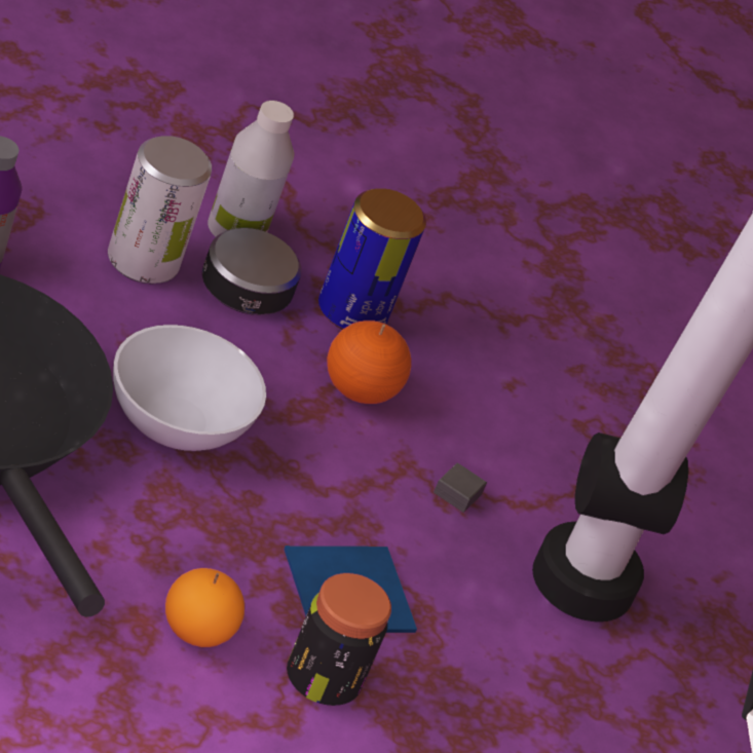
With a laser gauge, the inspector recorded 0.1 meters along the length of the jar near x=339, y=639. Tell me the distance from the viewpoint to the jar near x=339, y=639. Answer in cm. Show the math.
True size = 10.0 cm (as stated)
Edges: (314, 701), (365, 577)
Size in pixels = sqrt((365 - 314)**2 + (701 - 577)**2) = 134 px
Focal length ~ 3040 px
Depth = focal length * true size / size in pixels = 3040 * 10.0 / 134 = 226.9 cm
